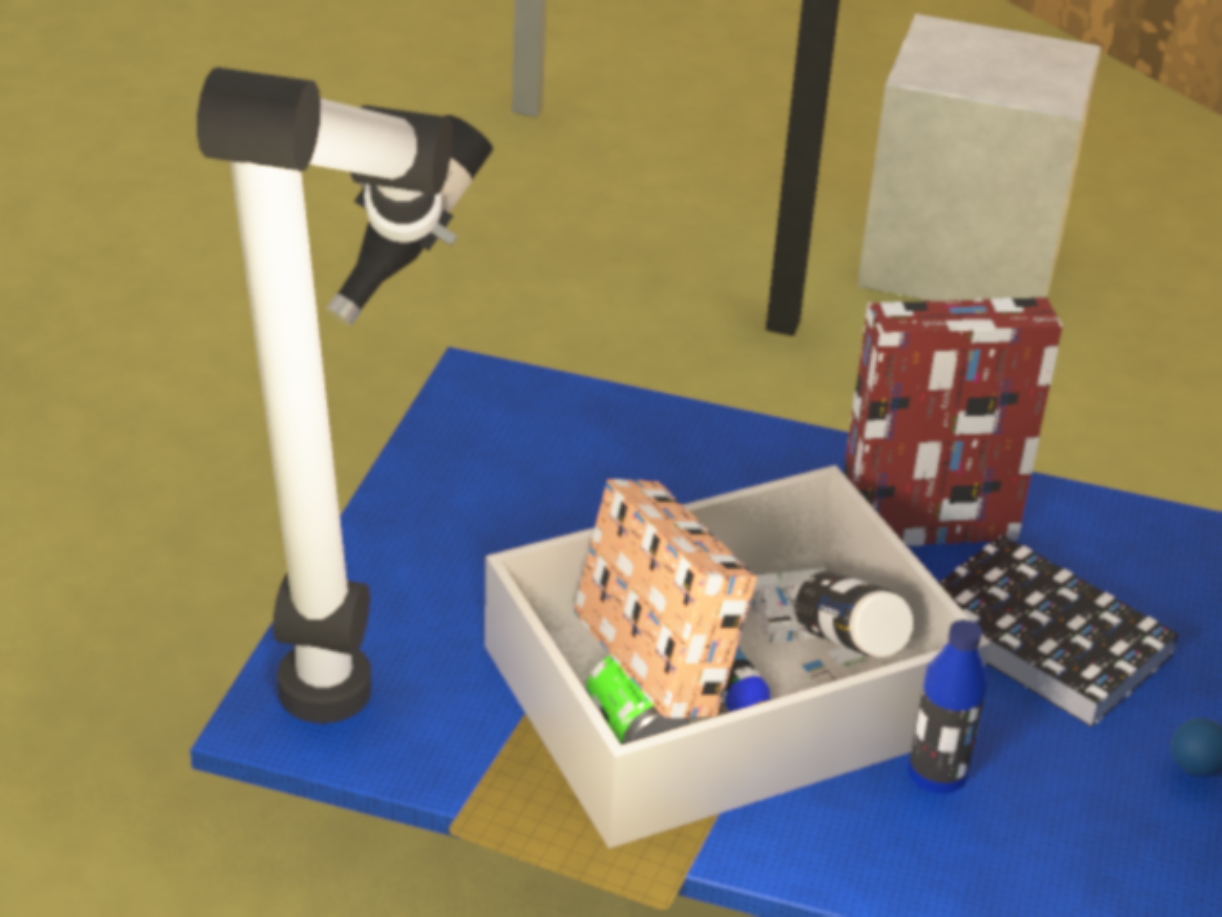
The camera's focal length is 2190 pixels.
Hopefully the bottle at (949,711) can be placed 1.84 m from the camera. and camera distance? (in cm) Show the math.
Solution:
True span ≈ 5.5 cm
Edges: (921, 700), (980, 712)
Apparent span = √((980 − 921)² + (712 − 700)²) = 60 px
Distance = focal length × true span / apparent span = 2190 × 5.5 / 60 = 200.8 cm
